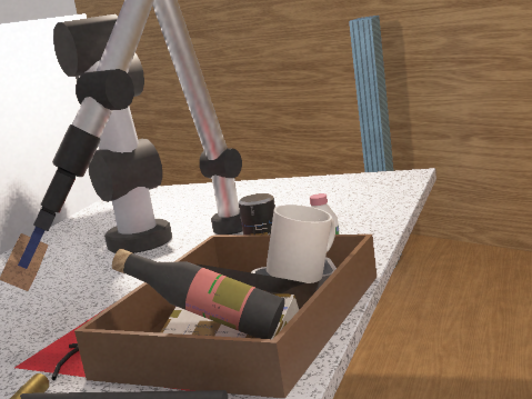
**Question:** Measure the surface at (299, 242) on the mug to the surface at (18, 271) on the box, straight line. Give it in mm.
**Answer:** Approximately 440 mm

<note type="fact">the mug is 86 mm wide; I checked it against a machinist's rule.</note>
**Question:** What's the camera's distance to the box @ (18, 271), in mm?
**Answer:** Approximately 1177 mm

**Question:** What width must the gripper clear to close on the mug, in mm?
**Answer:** 86 mm

